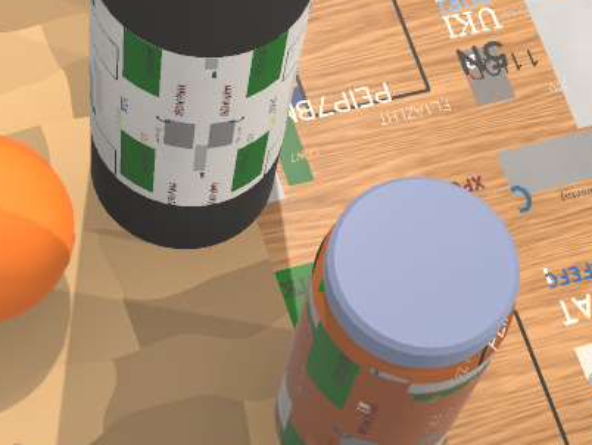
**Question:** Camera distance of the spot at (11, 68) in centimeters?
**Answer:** 71.3

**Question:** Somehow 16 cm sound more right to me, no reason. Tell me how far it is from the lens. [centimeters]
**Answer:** 71.3

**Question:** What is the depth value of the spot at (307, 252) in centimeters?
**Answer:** 69.3

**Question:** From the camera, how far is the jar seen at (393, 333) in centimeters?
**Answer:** 51.3

